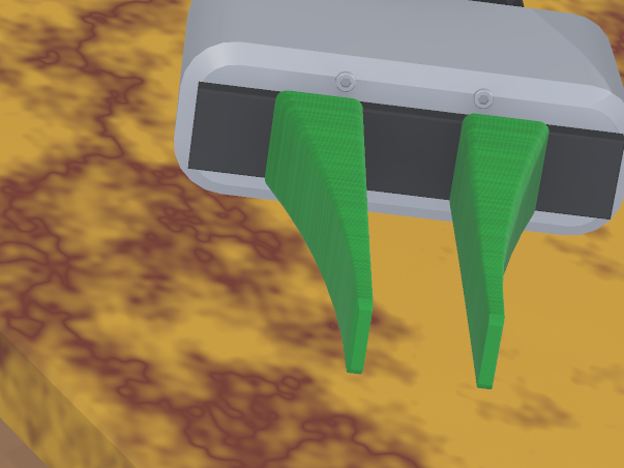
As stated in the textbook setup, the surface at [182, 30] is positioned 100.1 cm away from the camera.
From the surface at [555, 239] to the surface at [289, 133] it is 27.2 cm.
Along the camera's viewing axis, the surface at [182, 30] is 100.1 cm out.
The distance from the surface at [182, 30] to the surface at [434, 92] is 32 cm.
